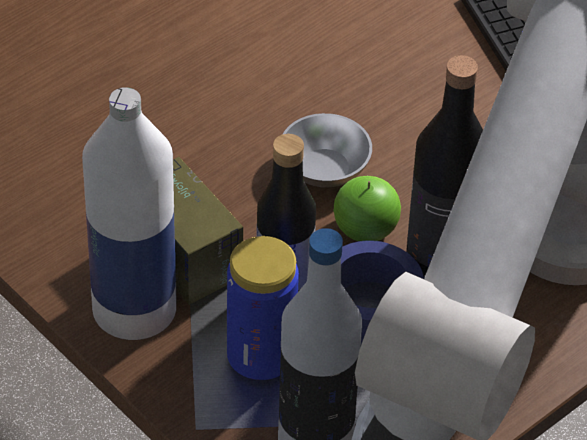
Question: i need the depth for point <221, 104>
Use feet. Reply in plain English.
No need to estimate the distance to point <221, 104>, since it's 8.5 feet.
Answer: According to the information above, 8.5 feet.

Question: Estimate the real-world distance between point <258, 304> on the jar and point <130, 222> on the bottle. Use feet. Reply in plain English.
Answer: It comes to 0.5 feet.

